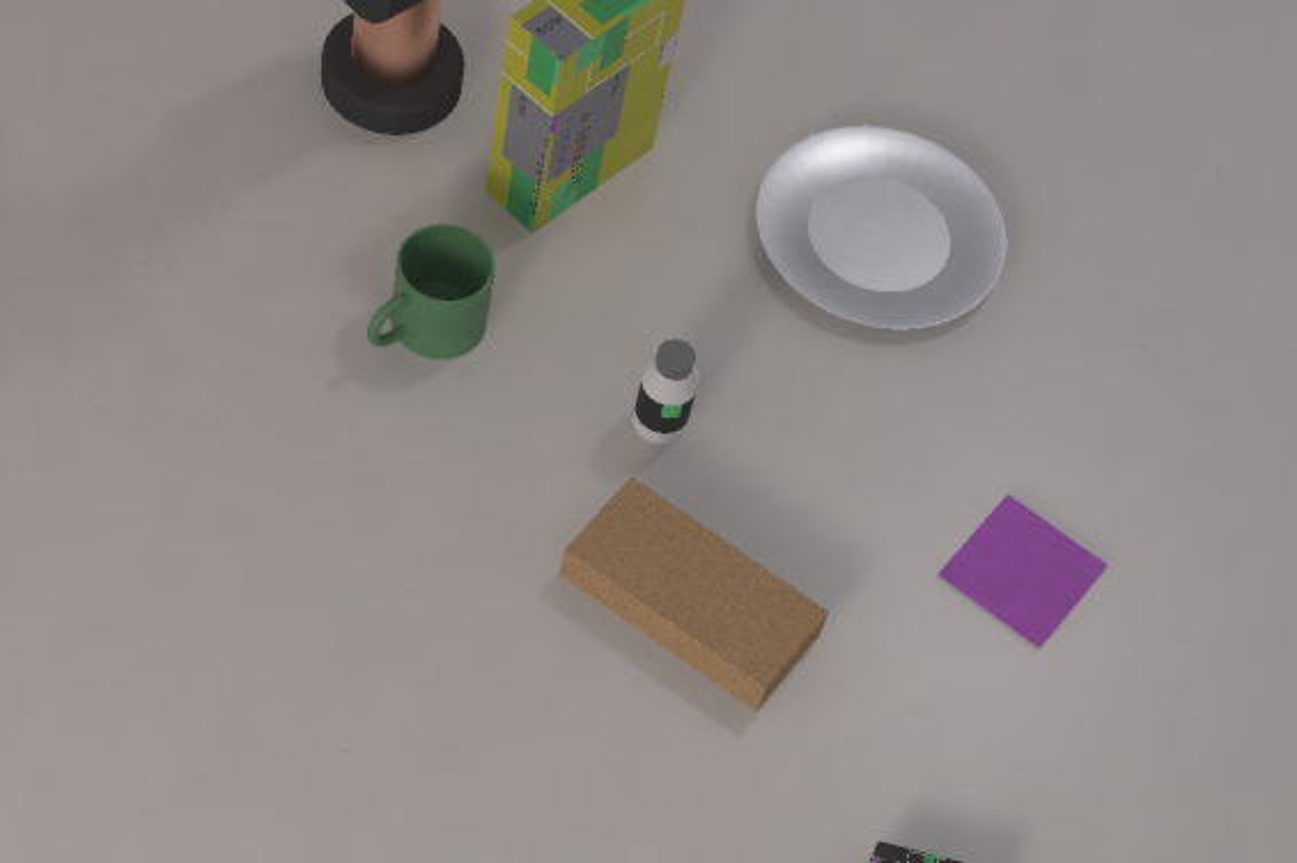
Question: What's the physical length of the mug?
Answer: 11 cm.

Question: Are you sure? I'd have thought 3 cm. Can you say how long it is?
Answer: 11 cm.

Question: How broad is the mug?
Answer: 7 cm.

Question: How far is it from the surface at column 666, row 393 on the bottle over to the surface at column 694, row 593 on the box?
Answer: 16 cm.

